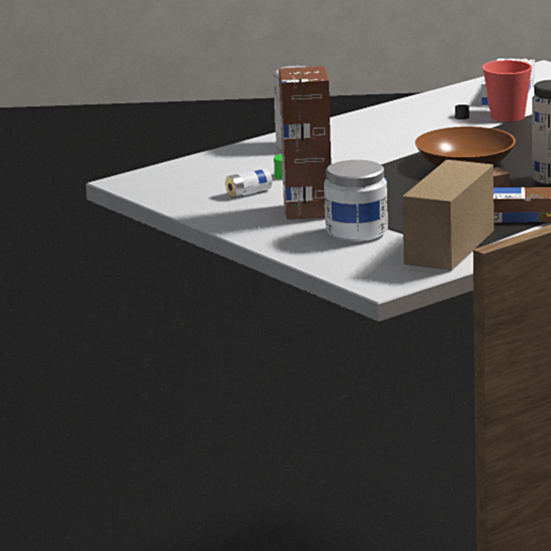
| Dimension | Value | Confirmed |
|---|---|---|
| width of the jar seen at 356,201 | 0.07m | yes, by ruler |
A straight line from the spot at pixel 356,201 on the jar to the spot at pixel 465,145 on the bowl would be 0.35m long.
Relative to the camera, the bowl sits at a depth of 3.49m.
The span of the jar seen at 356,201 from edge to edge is 0.07m.
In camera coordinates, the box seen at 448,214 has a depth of 3.08m.
